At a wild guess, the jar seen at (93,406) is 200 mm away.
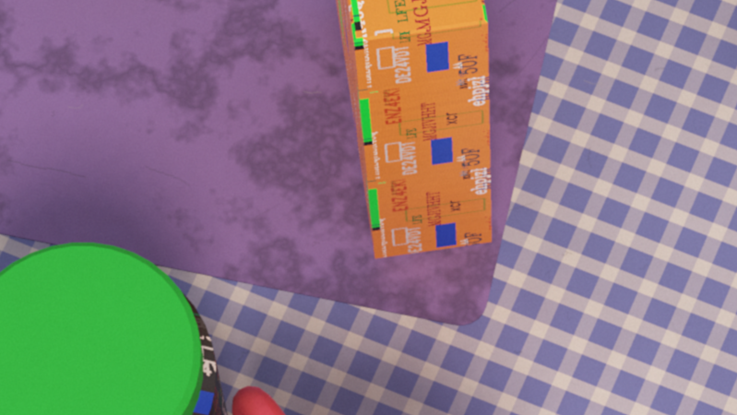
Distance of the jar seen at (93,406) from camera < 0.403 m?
no
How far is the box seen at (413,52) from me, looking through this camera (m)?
1.087 m
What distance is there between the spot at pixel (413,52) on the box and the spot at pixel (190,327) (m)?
0.11 m
